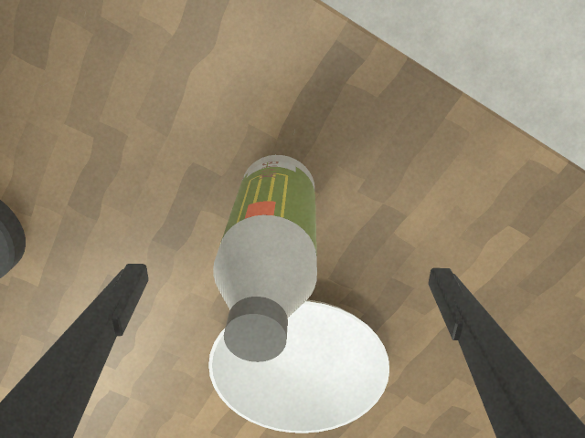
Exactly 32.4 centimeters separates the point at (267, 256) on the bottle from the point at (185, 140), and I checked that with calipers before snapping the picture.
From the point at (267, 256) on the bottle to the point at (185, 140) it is 32.4 centimeters.
